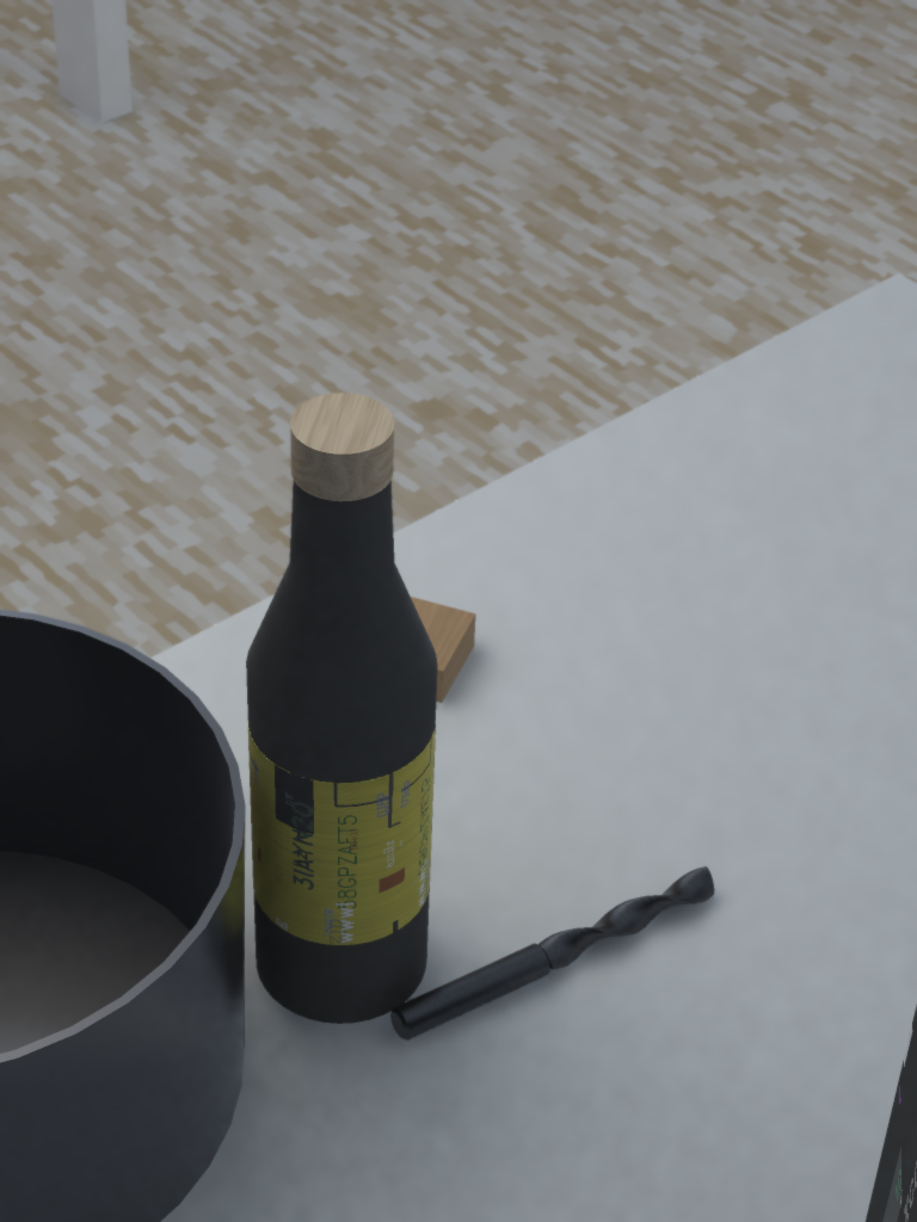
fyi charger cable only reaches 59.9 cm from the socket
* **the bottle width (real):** 5.8 cm
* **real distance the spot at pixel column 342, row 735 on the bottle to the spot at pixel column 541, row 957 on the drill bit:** 14.3 cm
